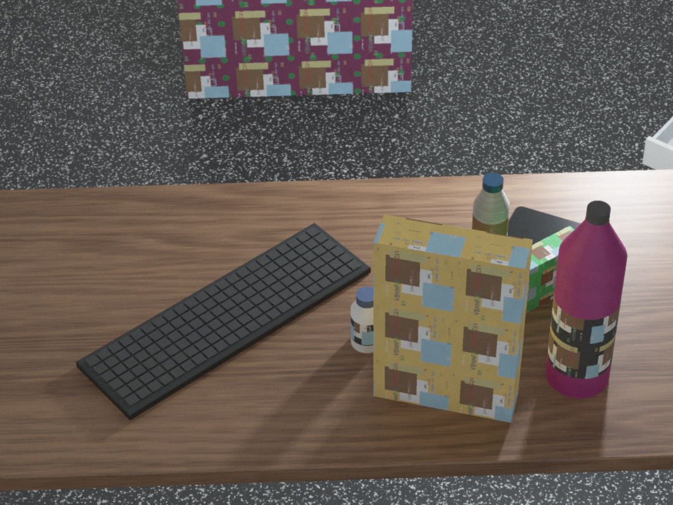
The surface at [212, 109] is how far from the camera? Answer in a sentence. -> Measured from the camera, the surface at [212, 109] is 13.5 feet away.
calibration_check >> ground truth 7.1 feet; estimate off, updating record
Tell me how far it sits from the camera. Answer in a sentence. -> The distance from the camera to the surface at [212, 109] is 7.1 feet.
